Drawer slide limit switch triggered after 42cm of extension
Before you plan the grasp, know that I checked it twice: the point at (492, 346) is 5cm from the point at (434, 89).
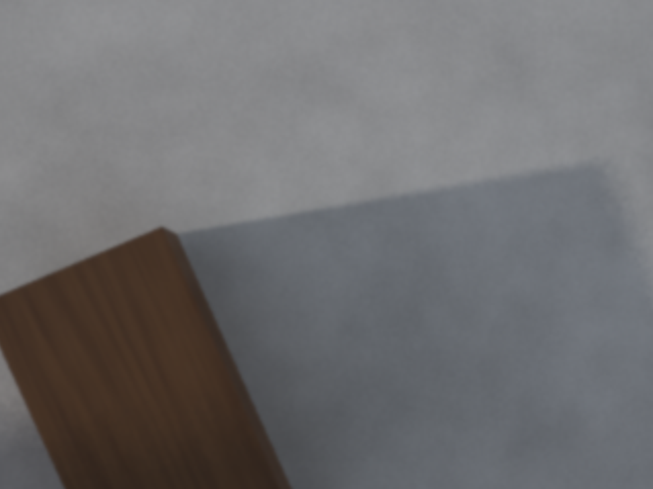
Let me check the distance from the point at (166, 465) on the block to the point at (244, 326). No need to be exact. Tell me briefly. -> 4cm
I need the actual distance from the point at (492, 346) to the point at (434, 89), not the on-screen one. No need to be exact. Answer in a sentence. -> That's given as 5cm.
